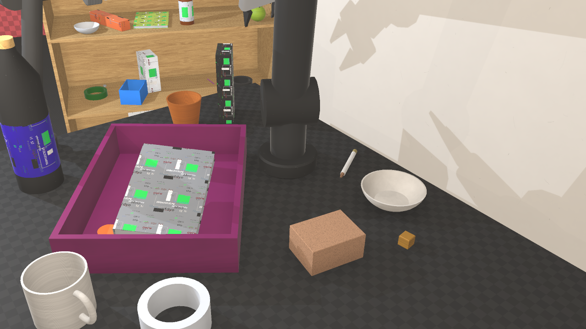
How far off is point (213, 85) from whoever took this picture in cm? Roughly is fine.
The camera is 245 cm from point (213, 85).
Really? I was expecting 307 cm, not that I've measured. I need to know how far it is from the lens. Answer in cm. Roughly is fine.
Looks like 245 cm.
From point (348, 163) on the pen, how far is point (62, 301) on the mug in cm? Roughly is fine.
About 66 cm, straight-line.
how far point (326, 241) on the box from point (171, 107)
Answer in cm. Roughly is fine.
roughly 59 cm
